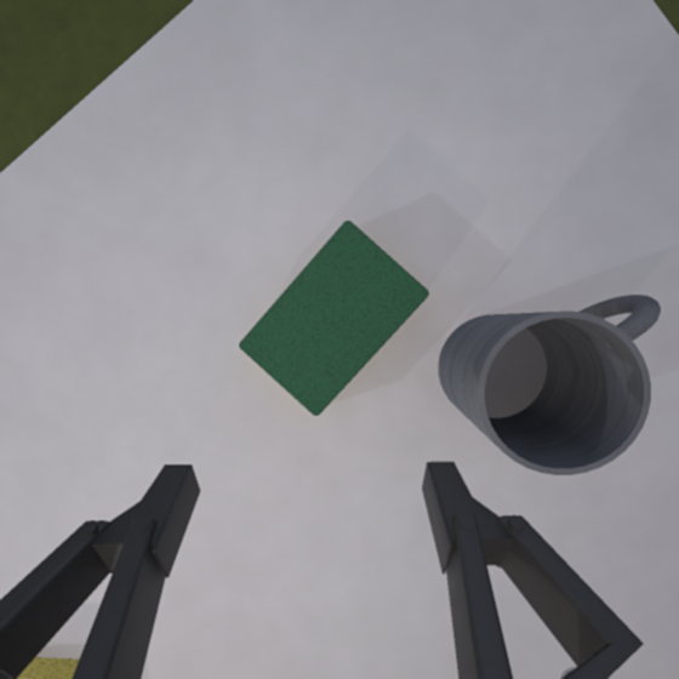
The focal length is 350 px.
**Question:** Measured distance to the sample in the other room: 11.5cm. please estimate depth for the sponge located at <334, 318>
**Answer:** 22.1cm.

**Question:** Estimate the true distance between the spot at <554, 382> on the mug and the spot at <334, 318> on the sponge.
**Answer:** 14.8cm.

